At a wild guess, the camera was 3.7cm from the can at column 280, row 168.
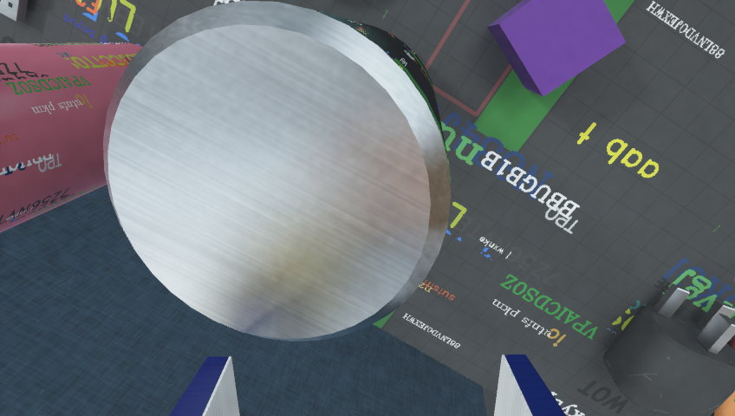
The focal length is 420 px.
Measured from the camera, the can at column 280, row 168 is 8cm away.
